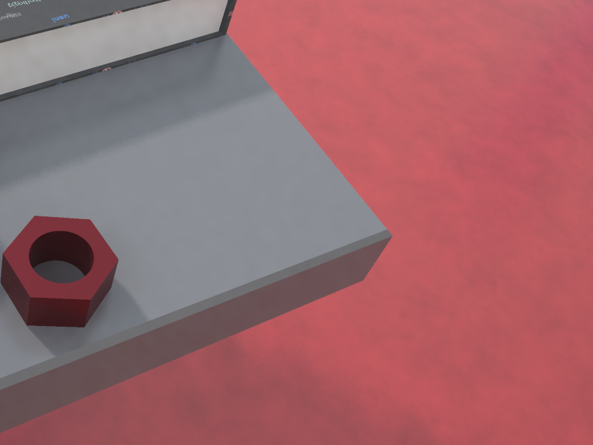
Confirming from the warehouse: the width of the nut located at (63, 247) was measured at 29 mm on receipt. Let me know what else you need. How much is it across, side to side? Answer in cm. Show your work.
True size = 2.9 cm (from the question)
So the width is 2.9 cm.
